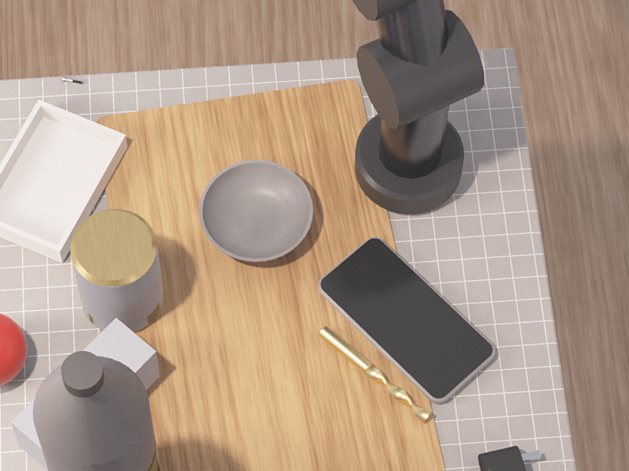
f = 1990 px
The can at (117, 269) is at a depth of 1.68 m.
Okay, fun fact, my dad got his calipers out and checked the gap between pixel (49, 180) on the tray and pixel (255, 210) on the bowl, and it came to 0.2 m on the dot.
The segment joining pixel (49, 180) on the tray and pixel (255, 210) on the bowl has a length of 0.2 m.
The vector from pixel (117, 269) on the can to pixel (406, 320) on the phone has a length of 0.28 m.
